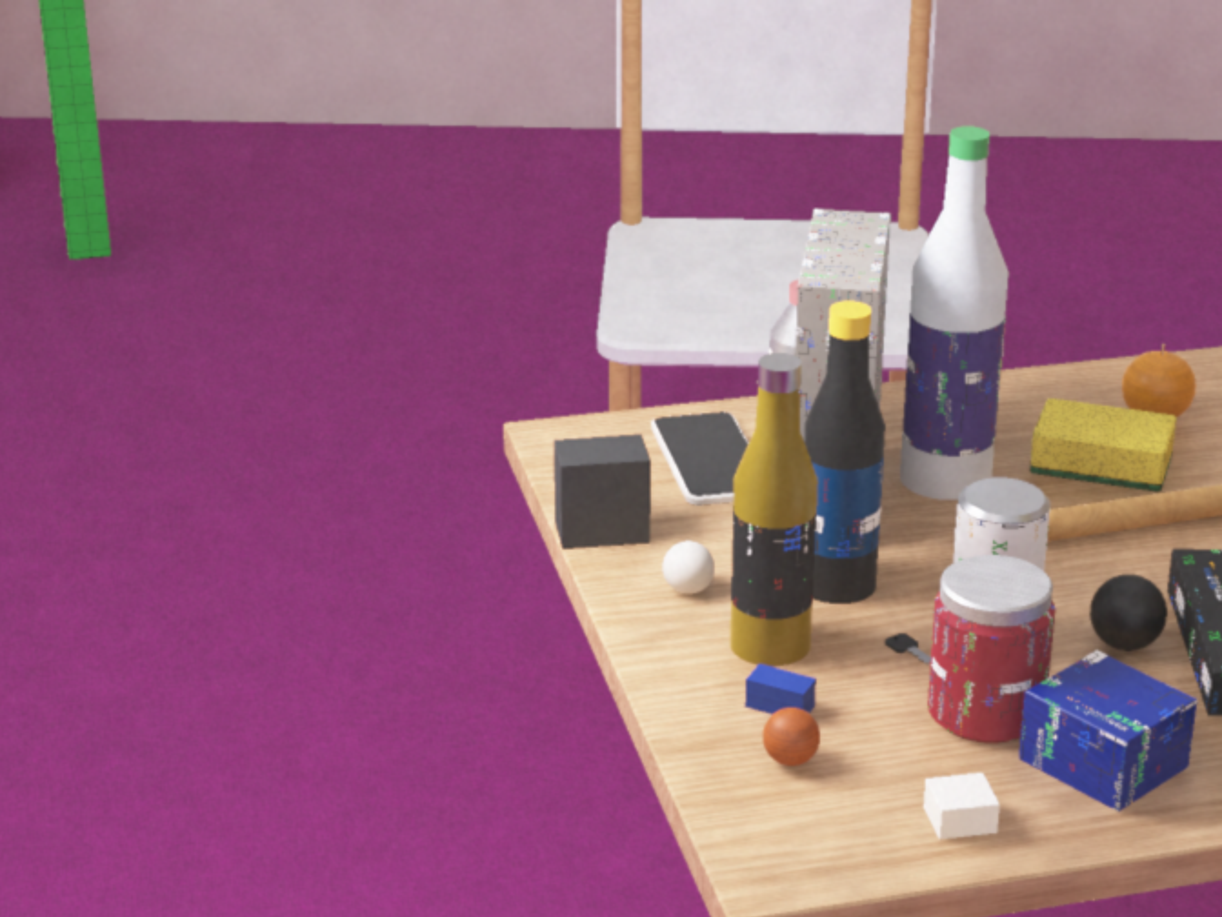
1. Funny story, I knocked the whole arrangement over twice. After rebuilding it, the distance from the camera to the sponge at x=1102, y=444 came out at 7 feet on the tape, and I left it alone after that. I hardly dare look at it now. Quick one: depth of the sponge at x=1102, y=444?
According to the information above, 7 feet.
